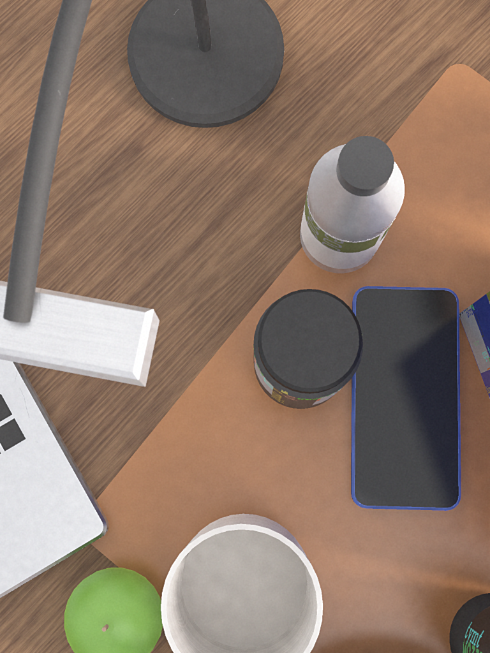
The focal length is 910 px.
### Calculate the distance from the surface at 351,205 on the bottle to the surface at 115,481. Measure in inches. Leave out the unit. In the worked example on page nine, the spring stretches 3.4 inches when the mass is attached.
9.9

